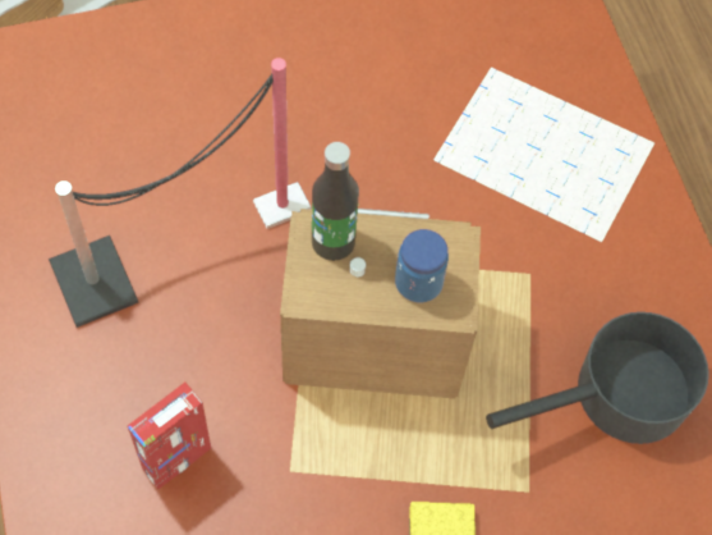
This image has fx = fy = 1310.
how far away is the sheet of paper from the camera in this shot About 2.13 metres.
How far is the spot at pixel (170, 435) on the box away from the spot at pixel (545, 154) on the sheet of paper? About 0.8 metres.
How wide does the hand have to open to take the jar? About 0.06 metres.
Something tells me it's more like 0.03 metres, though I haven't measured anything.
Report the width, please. About 0.06 metres.
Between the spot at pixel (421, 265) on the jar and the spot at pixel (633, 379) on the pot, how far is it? About 0.48 metres.
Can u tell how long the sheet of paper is About 0.29 metres.
